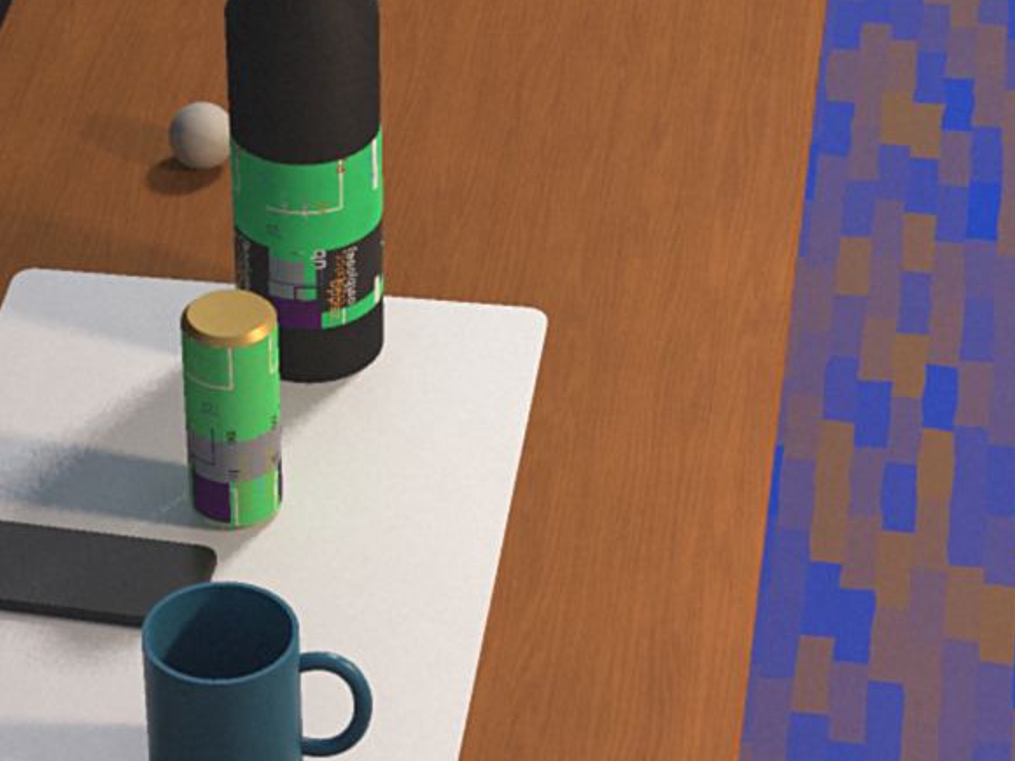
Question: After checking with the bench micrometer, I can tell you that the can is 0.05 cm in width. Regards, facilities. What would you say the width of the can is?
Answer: About 0.05 m, going by the photo. Is 0.05 cm a typo?

